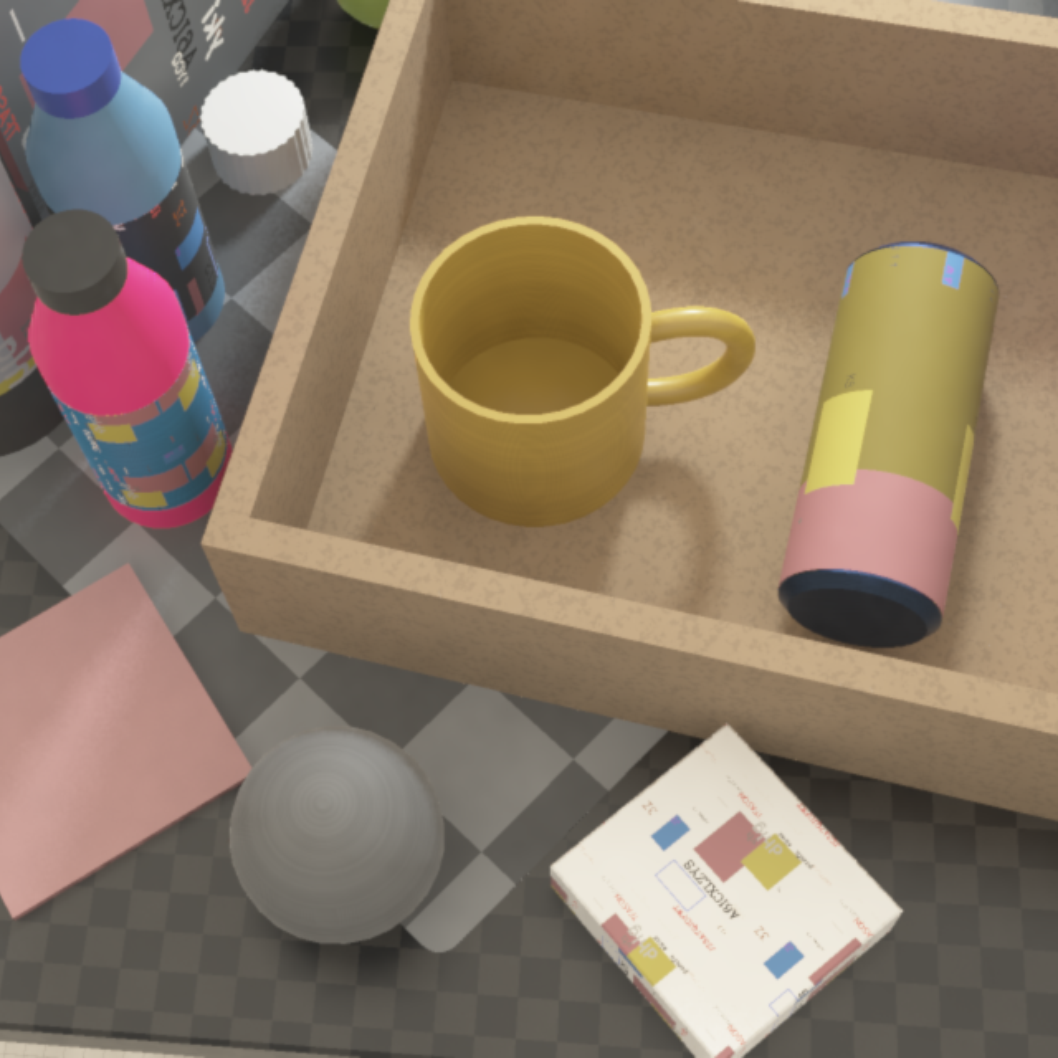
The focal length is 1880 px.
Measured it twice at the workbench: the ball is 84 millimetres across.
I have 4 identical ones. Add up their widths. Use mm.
336
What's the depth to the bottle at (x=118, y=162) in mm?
792
